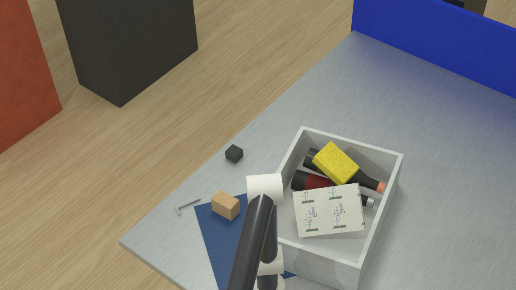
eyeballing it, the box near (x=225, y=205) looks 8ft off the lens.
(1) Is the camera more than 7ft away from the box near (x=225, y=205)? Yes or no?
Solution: no
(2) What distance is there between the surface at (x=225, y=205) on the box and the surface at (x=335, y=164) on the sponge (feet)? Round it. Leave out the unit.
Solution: 1
